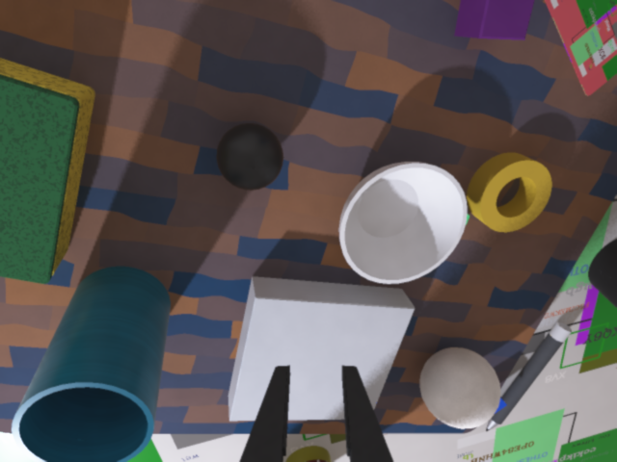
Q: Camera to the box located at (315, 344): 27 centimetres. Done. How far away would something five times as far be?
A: 135 centimetres
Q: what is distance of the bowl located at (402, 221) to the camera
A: 26.5 centimetres
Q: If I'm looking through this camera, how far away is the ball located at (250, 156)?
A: 19.6 centimetres
